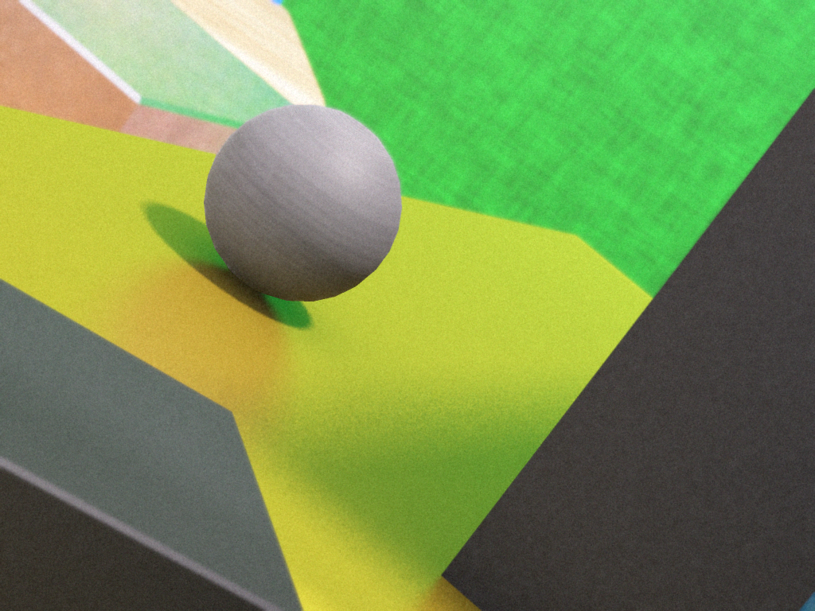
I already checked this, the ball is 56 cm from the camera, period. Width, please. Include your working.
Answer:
Depth: about 56.0 cm (given)
Edges: (204, 202), (401, 202)
Apparent size = 401 - 204 = 197 px
Focal length: about 2640 px
Physical size = depth * apparent size / focal length = 56.0 * 197 / 2640 = 4.2 cm
